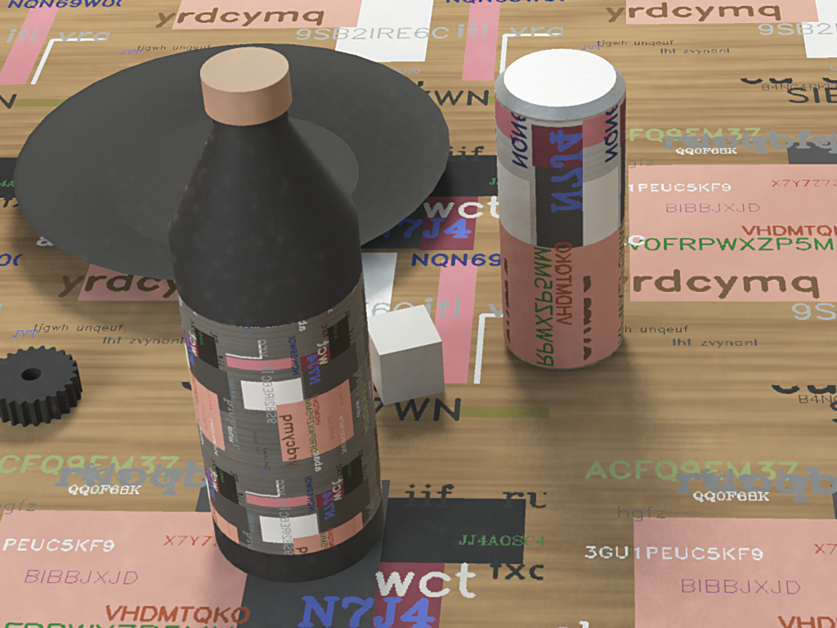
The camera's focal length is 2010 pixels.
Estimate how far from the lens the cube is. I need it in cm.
It's 85 cm away.
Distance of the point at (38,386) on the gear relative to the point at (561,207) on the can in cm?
~23.9 cm
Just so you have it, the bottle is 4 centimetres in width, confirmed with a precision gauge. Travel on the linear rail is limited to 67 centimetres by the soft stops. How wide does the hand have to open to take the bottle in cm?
I'll go with the given 4 cm.
